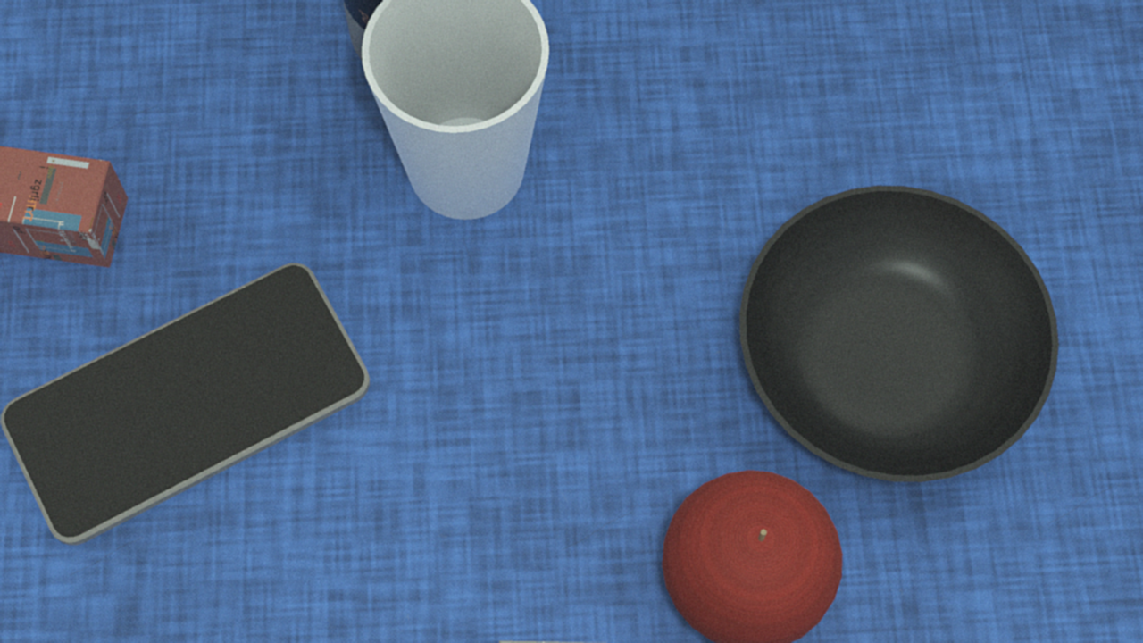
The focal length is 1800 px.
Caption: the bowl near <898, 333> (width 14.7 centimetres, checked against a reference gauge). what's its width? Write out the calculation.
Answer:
Actual size = 14.7 cm, as given
So the width is 14.7 cm.
